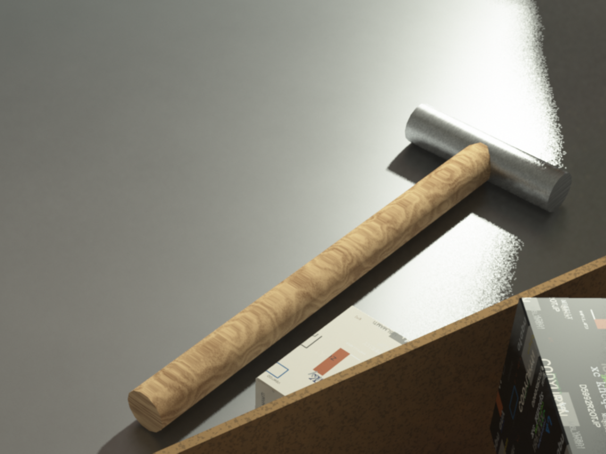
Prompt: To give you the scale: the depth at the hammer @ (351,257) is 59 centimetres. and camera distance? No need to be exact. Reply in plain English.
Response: I'll go with the given 59 centimetres.

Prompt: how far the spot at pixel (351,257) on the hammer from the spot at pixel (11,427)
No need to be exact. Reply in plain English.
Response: It comes to 15 centimetres.

